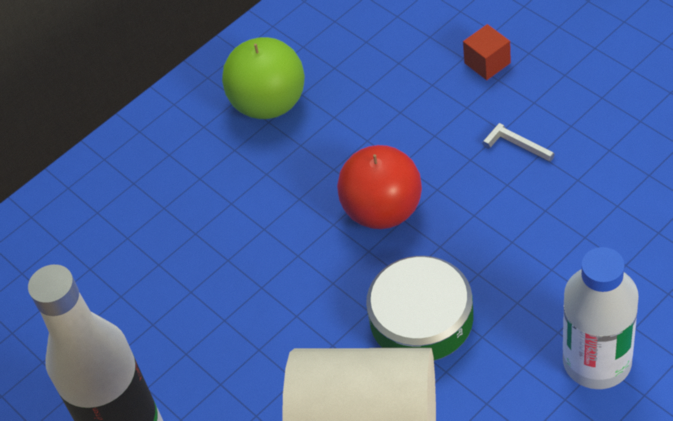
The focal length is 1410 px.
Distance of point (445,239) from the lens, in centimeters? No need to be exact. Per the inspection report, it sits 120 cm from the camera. 120 cm
